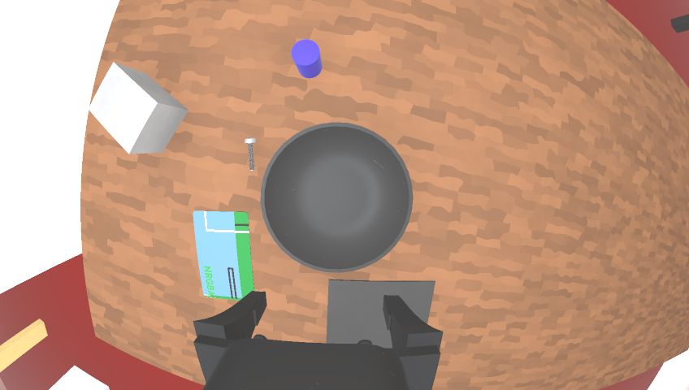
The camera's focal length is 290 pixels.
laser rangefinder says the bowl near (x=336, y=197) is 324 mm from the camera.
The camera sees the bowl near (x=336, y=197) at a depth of 324 mm.
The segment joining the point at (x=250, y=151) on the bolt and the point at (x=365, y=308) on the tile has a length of 236 mm.
